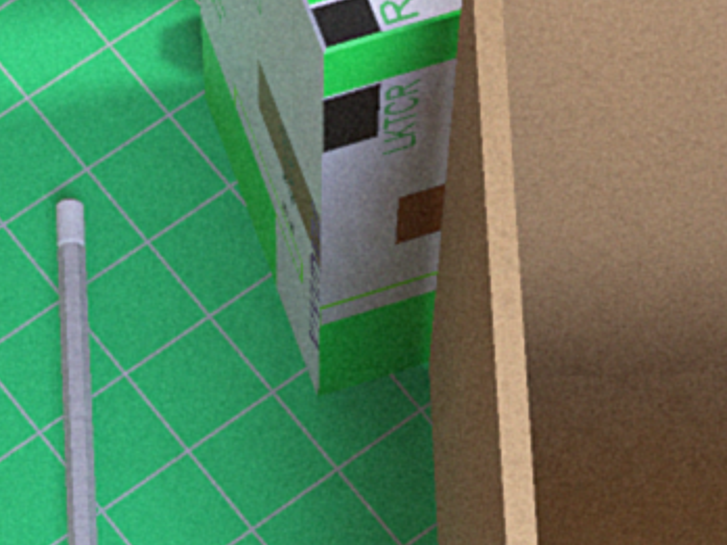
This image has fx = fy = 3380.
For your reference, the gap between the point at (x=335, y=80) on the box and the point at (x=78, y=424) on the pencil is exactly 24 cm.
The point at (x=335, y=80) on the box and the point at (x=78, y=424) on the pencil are 24 cm apart.
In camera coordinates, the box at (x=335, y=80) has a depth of 101 cm.
